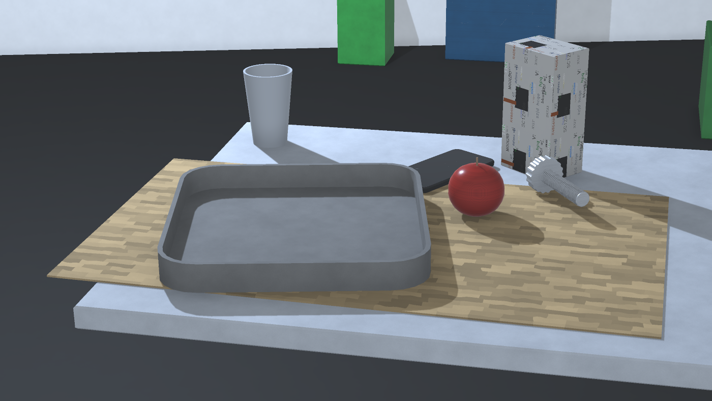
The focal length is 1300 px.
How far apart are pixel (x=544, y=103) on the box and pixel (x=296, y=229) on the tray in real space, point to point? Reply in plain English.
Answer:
Roughly 0.38m.
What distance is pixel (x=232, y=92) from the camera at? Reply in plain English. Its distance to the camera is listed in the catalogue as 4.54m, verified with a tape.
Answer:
The answer is 4.54m.
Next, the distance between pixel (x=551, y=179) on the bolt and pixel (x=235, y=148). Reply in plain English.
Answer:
0.48m
